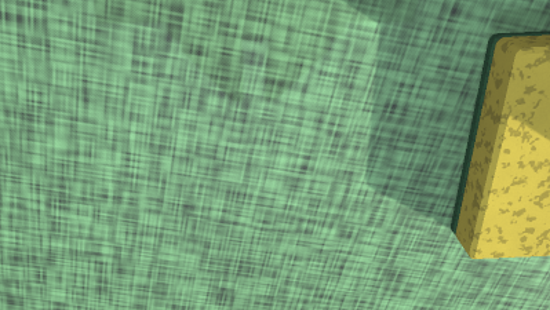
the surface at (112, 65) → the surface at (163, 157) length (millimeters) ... 49
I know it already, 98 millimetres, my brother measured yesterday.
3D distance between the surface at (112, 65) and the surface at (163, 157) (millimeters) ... 98
